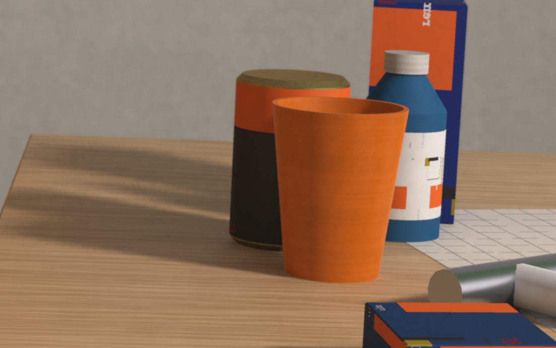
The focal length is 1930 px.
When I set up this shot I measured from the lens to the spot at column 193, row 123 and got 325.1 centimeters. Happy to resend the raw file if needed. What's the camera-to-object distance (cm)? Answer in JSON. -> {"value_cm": 325.1}
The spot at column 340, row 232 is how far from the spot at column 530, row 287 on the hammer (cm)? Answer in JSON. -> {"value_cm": 9.1}
